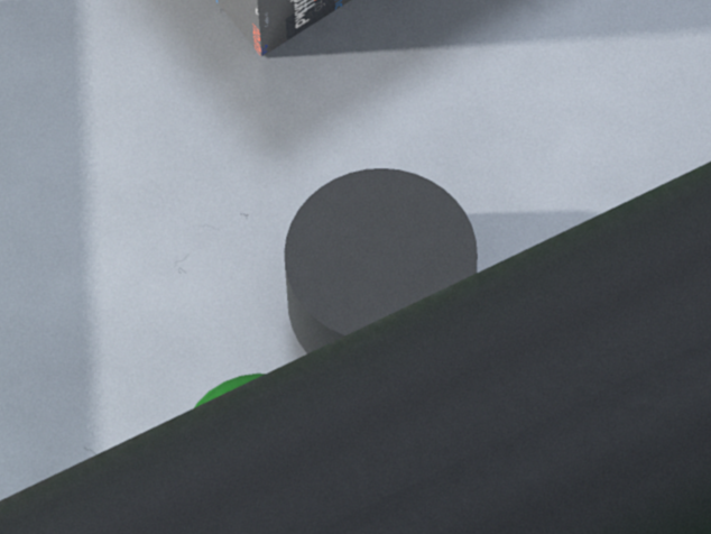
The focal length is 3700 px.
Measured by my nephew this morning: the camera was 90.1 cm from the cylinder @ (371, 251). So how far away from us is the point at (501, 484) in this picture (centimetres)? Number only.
40.6
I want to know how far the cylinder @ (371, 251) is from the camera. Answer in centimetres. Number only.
90.1
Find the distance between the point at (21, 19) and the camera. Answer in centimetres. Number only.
96.2
